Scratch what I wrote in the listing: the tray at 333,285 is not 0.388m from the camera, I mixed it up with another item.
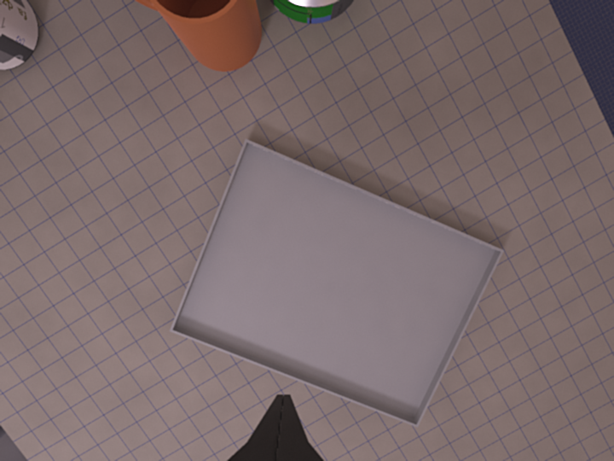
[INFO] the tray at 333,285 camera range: 0.313m
